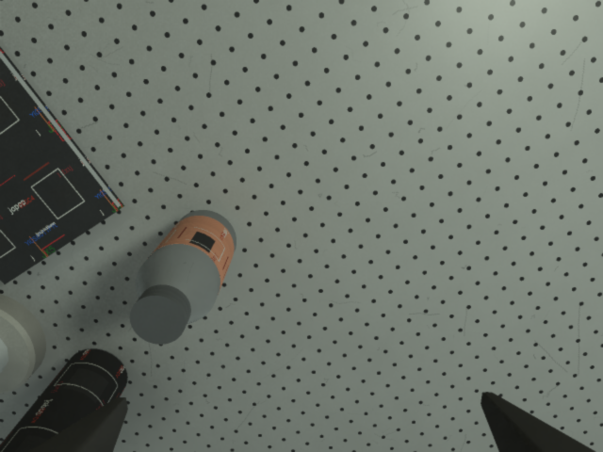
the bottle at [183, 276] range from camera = 26 centimetres
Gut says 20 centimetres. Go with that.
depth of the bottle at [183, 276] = 26 centimetres
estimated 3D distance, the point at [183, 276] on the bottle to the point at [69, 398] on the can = 16 centimetres
